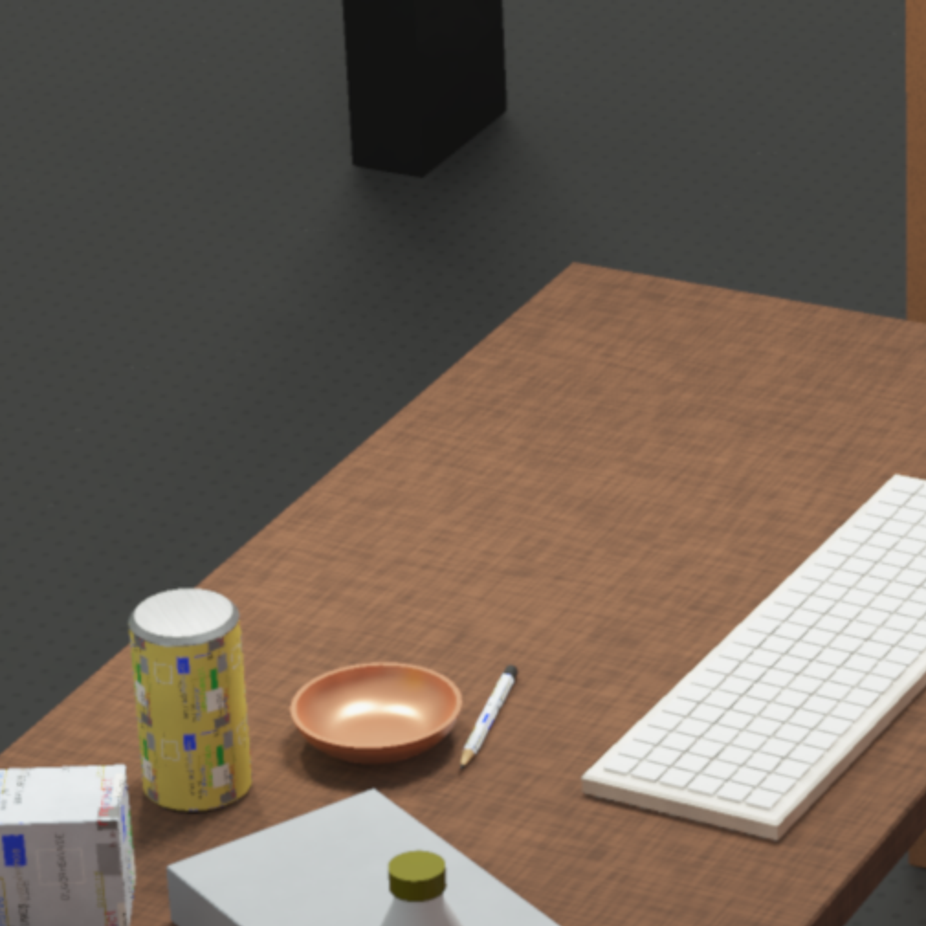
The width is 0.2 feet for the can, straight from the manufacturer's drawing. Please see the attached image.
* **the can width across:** 0.2 feet
